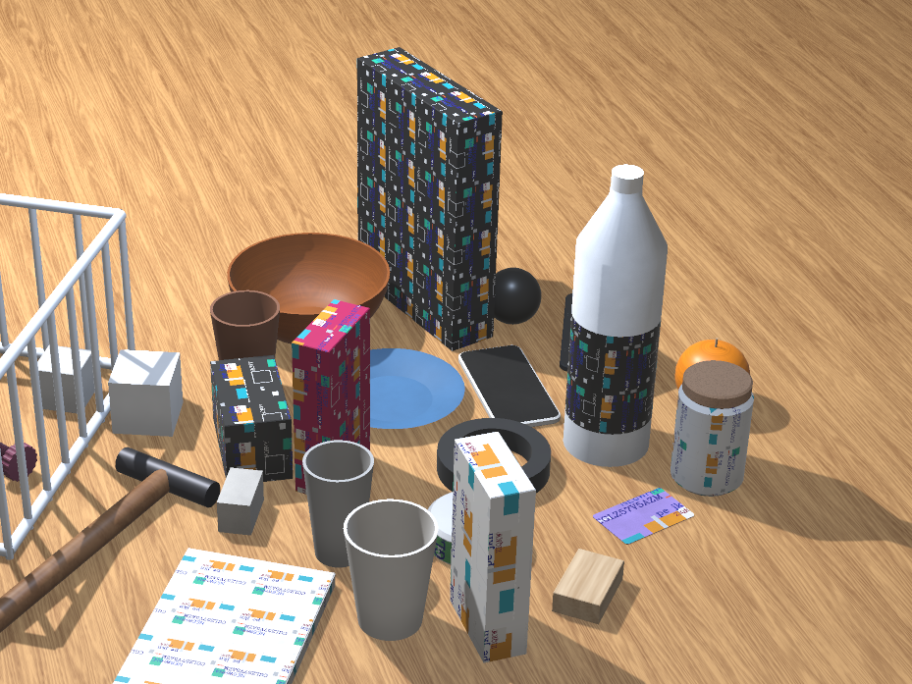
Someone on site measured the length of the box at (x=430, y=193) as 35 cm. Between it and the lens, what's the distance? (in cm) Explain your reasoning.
Physical size ≈ 35.0 cm (from the question)
Endpoints: (429, 66), (429, 333)
Apparent size = 333 − 66 = 267 px
Focal length ≈ 1930 px
Distance = focal length × physical size / apparent size = 1930 × 35.0 / 267 = 253.0 cm
